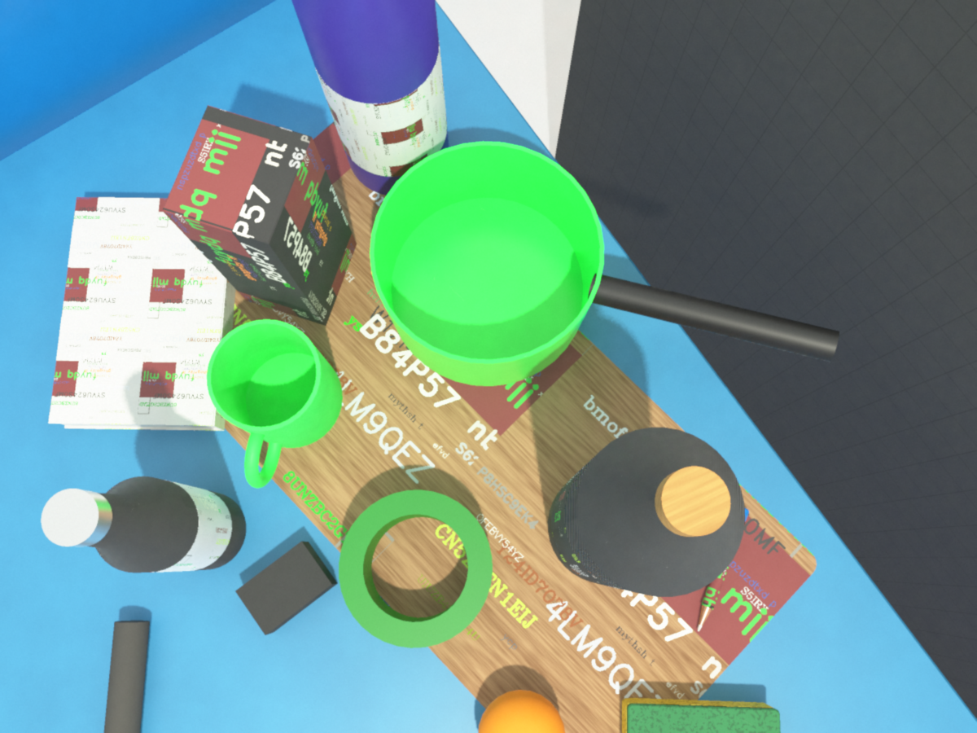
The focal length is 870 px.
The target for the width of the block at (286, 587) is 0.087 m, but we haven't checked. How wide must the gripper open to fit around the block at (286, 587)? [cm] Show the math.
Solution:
Distance: about 64.8 cm
Endpoints: (269, 565), (302, 609)
Apparent span = sqrt((302 - 269)^2 + (609 - 565)^2) = 55 px
Physical span = distance * apparent span / focal length = 64.8 * 55 / 870 = 4.1 cm
